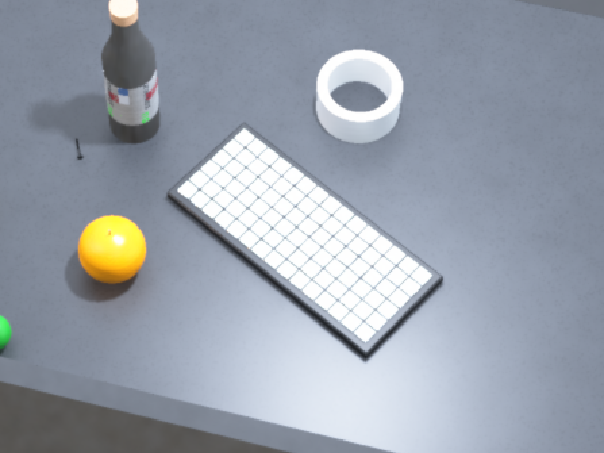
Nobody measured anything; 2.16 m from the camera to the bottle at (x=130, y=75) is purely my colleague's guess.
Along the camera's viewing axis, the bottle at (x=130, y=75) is 2.06 m out.
